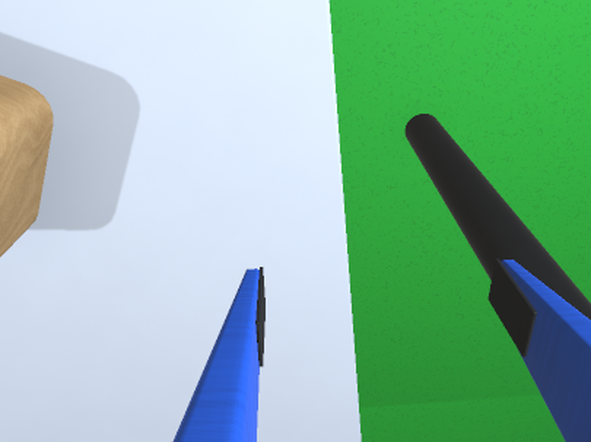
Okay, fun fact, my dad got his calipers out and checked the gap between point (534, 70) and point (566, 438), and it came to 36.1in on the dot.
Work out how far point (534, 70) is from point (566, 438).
36.1in

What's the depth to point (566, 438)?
2.2in

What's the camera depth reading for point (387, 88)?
33.2in

